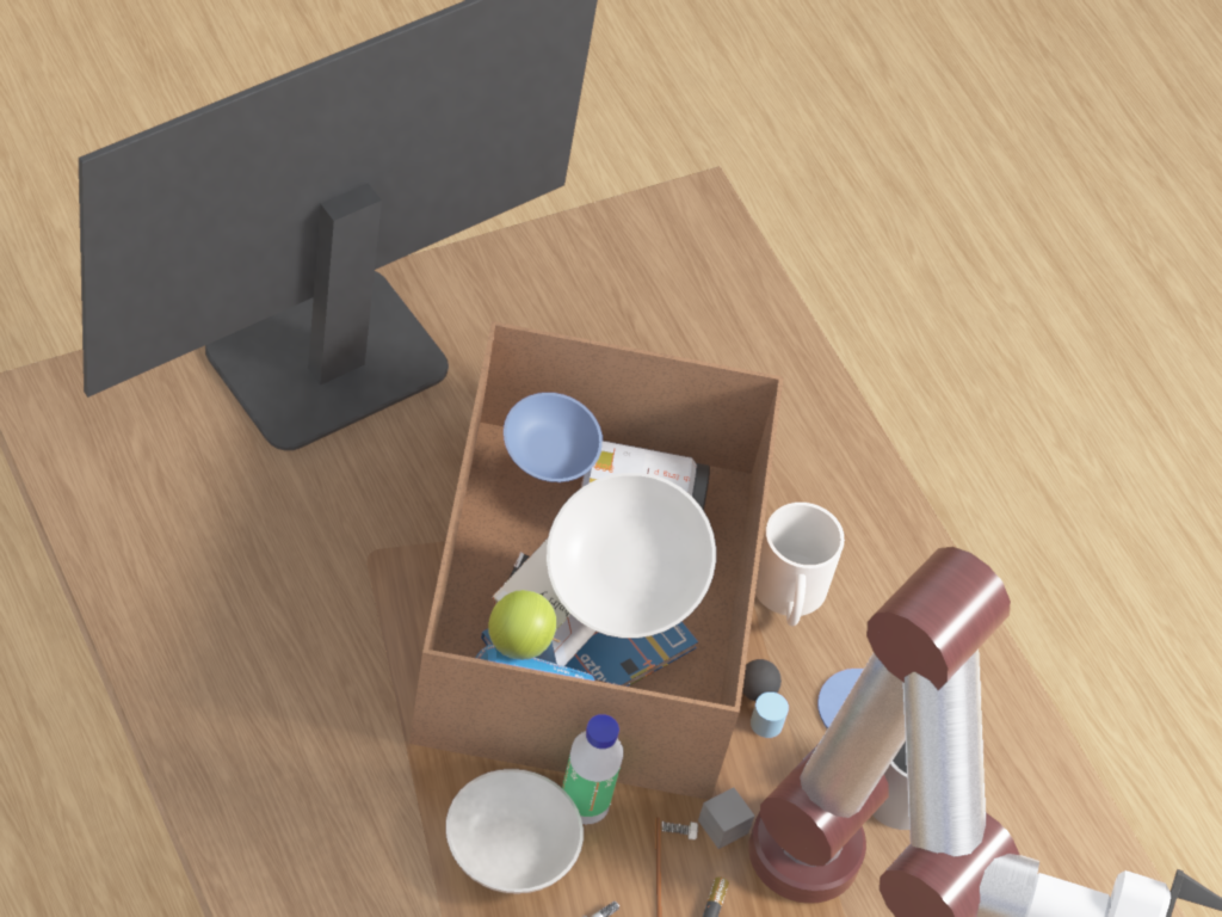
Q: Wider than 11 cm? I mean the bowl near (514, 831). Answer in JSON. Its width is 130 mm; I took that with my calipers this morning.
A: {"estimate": true}
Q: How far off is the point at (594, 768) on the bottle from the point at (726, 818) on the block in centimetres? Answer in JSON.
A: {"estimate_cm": 15}
